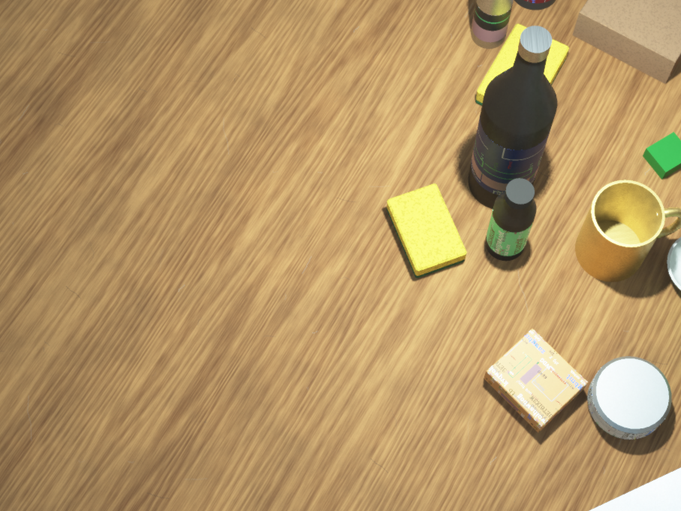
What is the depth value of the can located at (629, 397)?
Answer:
roughly 1.23m
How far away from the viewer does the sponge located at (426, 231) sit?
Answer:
roughly 1.32m
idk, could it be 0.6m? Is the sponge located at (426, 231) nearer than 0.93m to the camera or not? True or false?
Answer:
false
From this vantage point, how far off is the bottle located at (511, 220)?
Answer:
roughly 1.24m
